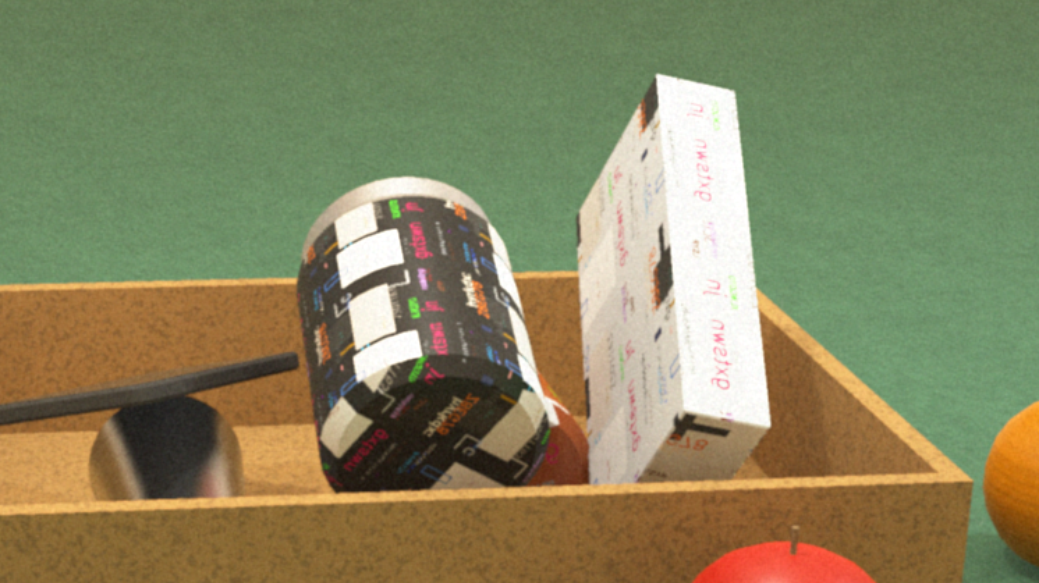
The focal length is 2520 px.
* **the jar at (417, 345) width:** 86 millimetres
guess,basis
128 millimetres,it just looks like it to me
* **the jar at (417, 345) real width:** 86 millimetres
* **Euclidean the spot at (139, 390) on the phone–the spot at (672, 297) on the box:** 214 millimetres
